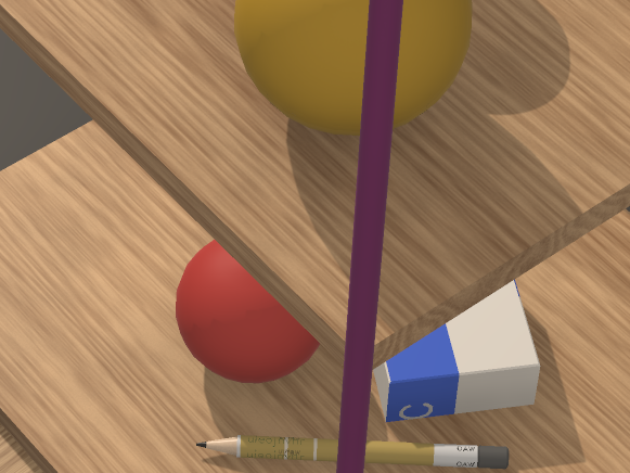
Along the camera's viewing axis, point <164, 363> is 1.213 m out.
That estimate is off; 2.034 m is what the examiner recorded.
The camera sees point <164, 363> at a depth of 2.034 m.
